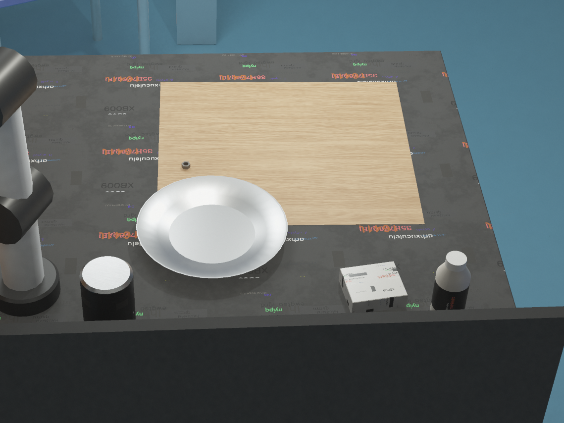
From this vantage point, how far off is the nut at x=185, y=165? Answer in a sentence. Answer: Its depth is about 6.9 ft.
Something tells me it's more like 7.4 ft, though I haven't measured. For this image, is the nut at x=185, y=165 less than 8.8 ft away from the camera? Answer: yep
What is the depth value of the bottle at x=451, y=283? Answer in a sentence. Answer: I'd say 6 ft.
